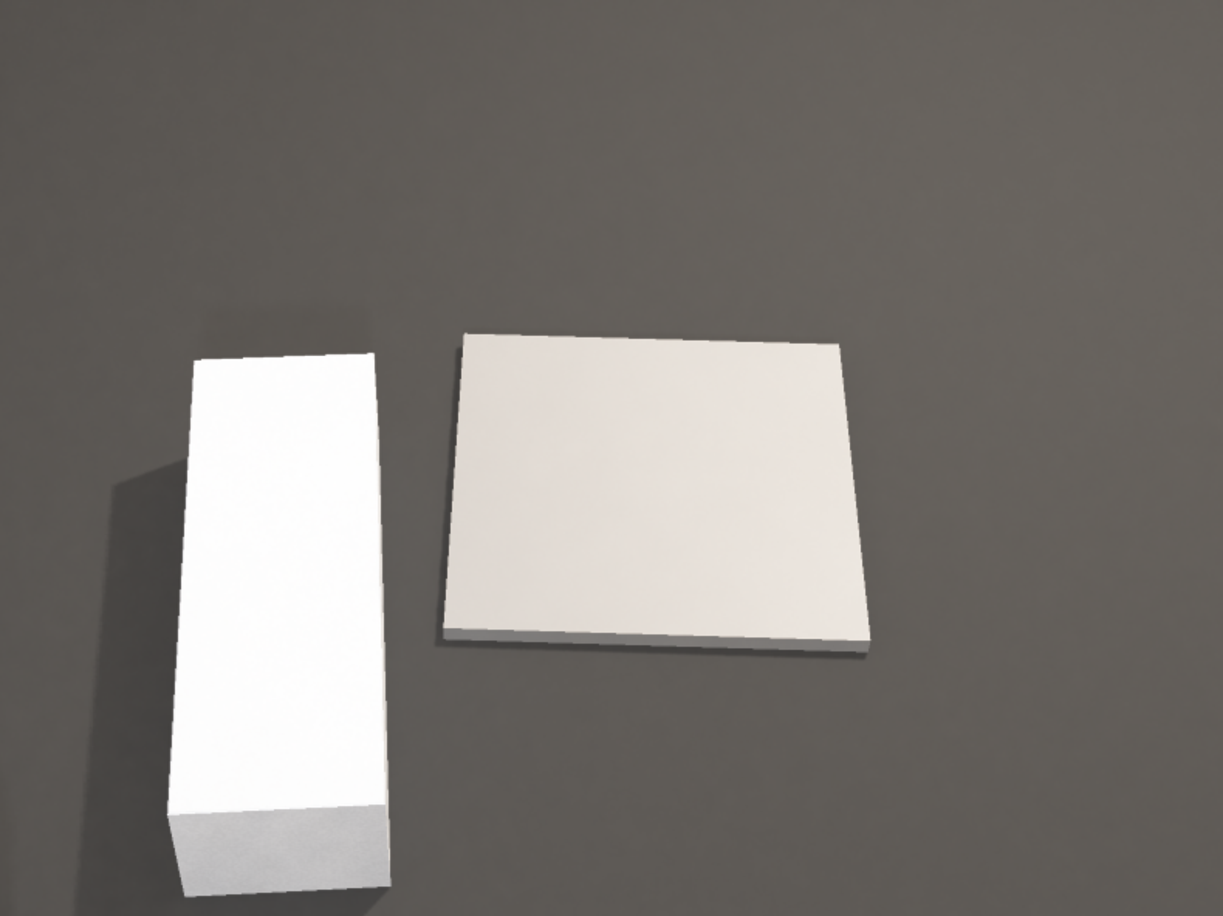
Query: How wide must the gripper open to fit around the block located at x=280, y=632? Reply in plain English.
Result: About 4.6 centimeters across.
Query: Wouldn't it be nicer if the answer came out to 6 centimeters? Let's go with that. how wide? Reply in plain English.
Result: I'd put it at 4.6 centimeters.
